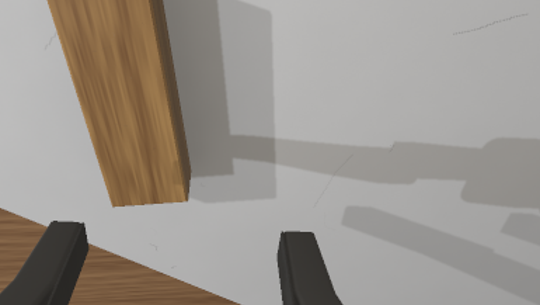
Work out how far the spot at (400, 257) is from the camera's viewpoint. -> 23.3cm
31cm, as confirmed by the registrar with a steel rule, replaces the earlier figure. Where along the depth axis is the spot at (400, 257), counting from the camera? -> 31cm
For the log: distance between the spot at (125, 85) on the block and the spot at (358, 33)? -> 11.7cm
